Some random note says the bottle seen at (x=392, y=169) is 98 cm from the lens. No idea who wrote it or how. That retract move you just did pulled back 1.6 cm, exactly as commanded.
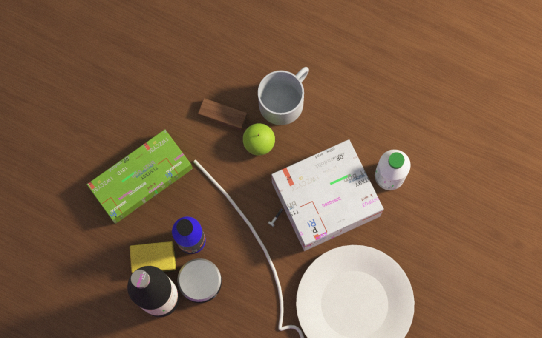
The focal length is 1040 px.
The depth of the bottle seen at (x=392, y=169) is 198 cm.
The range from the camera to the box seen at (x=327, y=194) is 201 cm.
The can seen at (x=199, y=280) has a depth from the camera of 201 cm.
